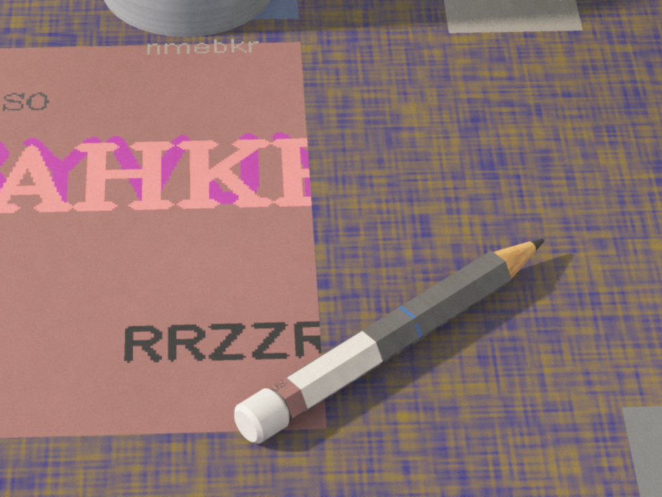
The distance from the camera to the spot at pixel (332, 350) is 48 cm.
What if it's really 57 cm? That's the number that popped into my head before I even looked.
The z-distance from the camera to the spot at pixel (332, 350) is 48 cm.
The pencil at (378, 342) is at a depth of 49 cm.
